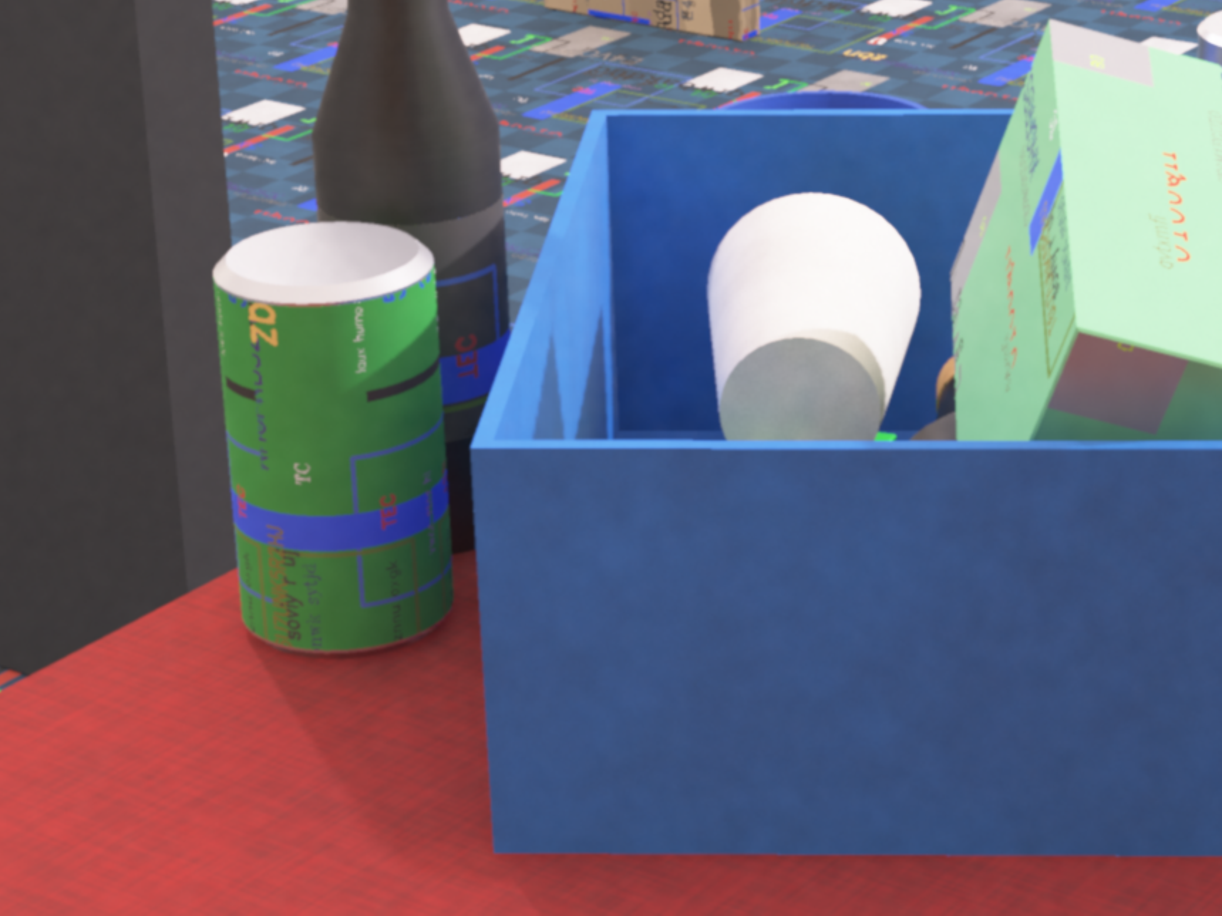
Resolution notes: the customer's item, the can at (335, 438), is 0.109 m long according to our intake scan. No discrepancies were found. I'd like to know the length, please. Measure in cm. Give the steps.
Physical size = 10.9 cm (as stated)
There's nothing to calculate: the length is 10.9 cm.
